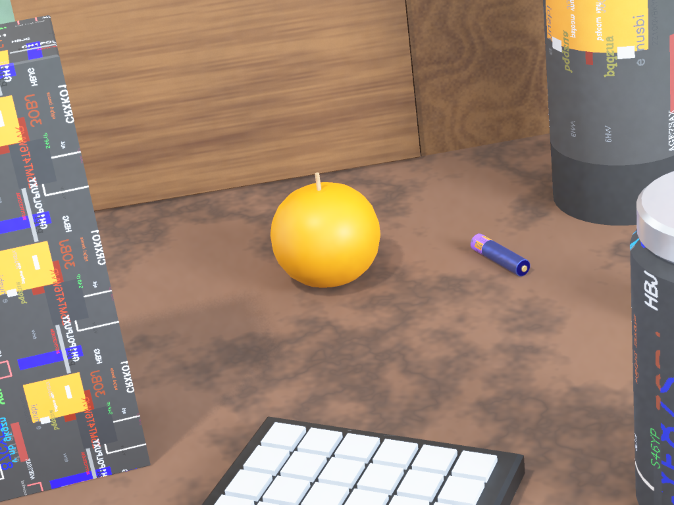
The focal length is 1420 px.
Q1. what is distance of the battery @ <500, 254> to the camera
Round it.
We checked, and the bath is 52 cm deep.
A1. 82 cm.

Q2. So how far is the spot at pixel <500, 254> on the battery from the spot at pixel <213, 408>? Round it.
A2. 20 cm.

